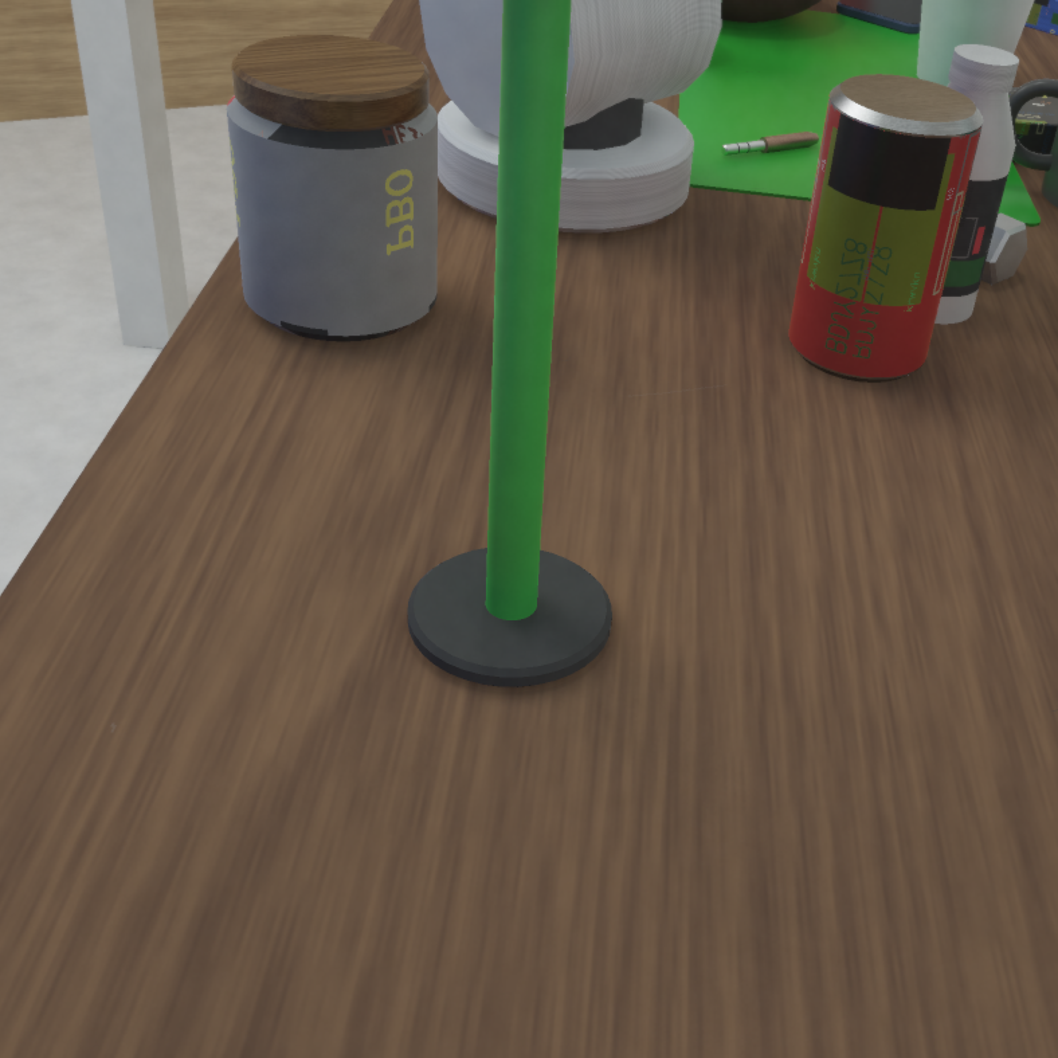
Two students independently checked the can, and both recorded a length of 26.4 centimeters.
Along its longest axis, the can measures 26.4 centimeters.
